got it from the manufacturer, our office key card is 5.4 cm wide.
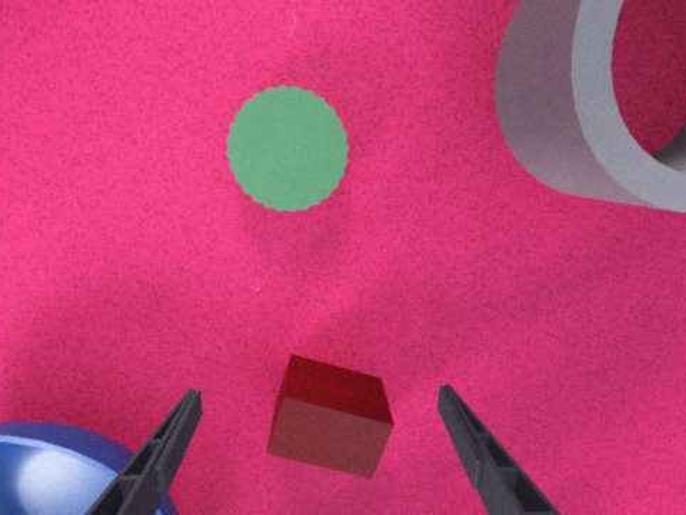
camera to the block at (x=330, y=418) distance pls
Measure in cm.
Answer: 15
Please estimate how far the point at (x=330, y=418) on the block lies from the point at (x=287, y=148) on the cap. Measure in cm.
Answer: 11
